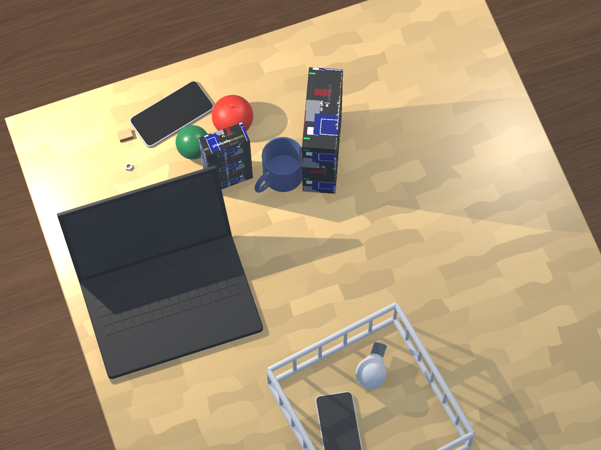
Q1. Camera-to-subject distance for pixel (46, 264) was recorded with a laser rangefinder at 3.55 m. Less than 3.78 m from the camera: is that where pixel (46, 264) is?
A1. Yep

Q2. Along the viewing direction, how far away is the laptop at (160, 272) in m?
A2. 2.82

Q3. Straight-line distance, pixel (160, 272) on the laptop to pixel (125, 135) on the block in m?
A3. 0.25

